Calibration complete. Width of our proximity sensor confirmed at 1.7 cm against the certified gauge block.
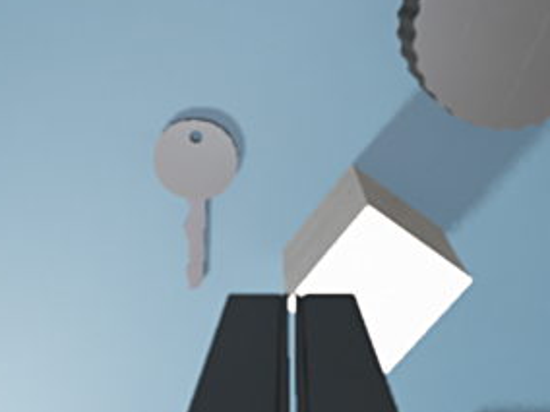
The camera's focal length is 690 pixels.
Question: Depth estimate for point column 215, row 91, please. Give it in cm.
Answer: Relative to the camera, point column 215, row 91 sits at a depth of 20.6 cm.

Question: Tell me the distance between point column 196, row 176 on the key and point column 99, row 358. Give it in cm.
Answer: A straight line from point column 196, row 176 on the key to point column 99, row 358 would be 7.6 cm long.

